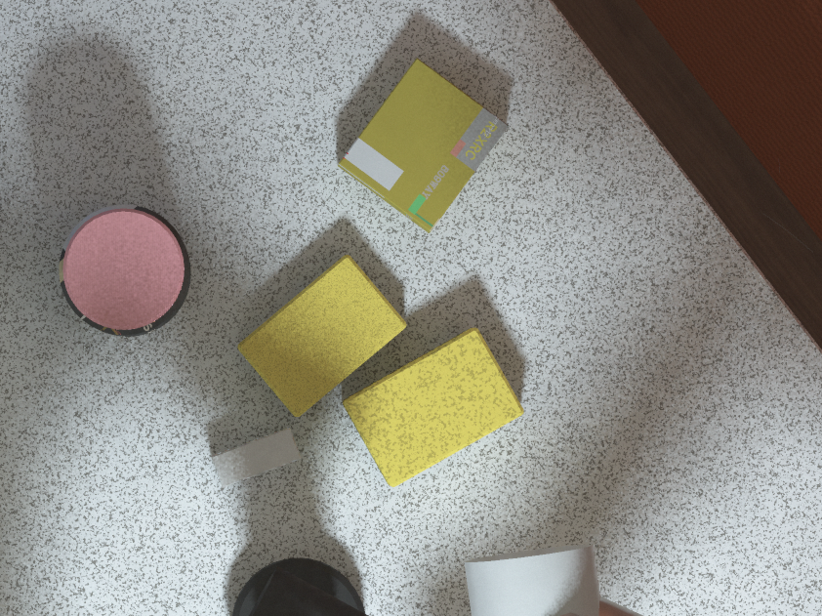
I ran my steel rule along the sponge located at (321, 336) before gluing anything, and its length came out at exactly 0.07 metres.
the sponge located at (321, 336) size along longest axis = 0.07 metres
